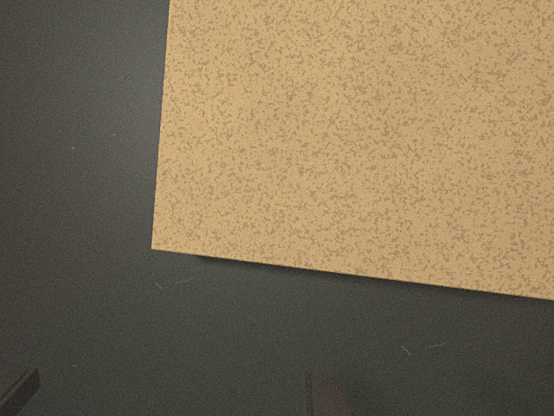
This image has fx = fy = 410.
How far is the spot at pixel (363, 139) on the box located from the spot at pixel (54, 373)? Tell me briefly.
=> My estimate is 292 mm.
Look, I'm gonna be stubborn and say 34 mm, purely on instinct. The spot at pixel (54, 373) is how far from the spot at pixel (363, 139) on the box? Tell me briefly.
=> It's about 292 mm.
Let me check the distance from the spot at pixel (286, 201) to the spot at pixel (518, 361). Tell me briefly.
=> That's roughly 186 mm.
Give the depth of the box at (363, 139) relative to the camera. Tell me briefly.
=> I'd say 225 mm.
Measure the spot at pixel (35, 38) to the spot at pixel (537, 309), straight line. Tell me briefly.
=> approx 399 mm
